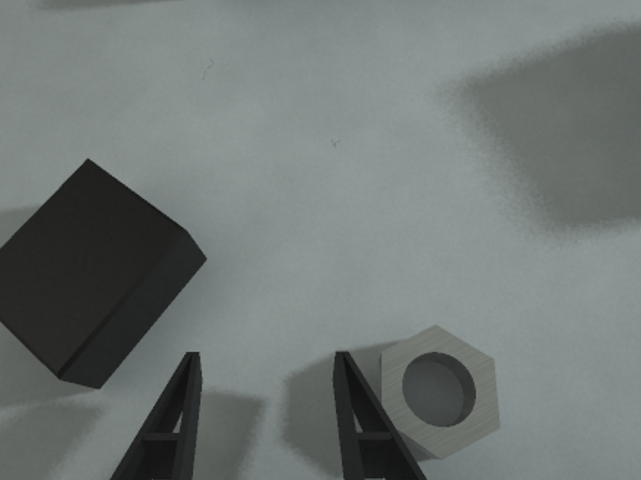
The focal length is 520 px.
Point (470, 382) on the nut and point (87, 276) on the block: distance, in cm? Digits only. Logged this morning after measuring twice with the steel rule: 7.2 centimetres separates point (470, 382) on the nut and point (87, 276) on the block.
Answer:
7.2
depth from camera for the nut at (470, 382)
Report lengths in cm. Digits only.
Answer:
9.7
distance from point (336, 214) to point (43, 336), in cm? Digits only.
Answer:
6.4
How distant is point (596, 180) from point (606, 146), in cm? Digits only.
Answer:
0.9
